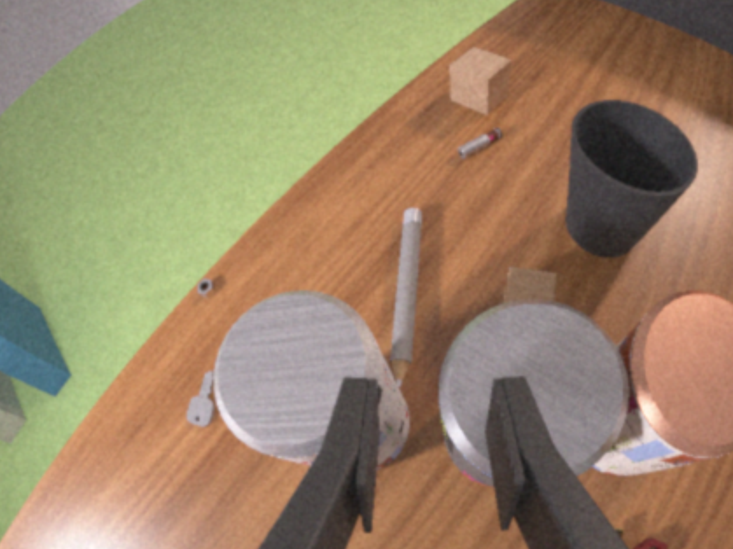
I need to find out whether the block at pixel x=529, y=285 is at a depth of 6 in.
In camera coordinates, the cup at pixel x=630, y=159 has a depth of 10 in.
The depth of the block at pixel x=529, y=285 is 10 in.
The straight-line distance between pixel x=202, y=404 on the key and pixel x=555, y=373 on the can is 9 in.
